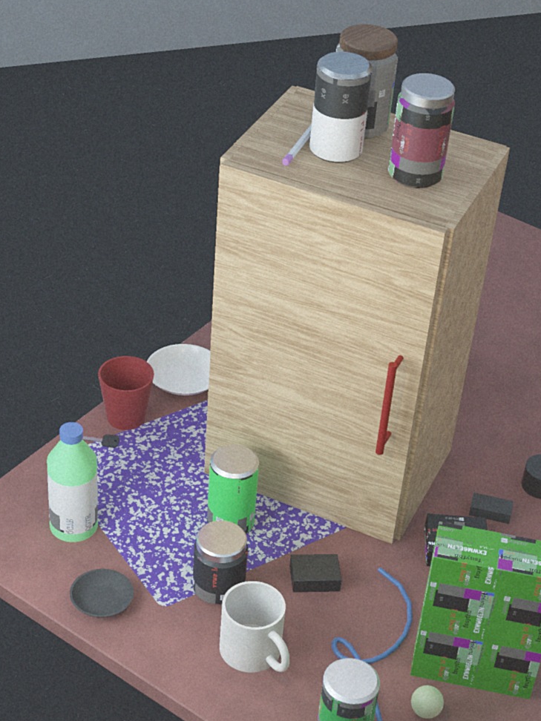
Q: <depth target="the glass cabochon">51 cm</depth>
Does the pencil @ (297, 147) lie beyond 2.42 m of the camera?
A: nope
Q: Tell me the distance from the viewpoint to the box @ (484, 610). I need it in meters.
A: Measured from the camera, the box @ (484, 610) is 1.76 m away.
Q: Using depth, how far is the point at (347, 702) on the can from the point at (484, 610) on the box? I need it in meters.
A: The segment joining the point at (347, 702) on the can and the point at (484, 610) on the box has a length of 0.21 m.
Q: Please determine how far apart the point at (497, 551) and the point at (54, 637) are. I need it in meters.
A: The vector from the point at (497, 551) to the point at (54, 637) has a length of 1.25 m.
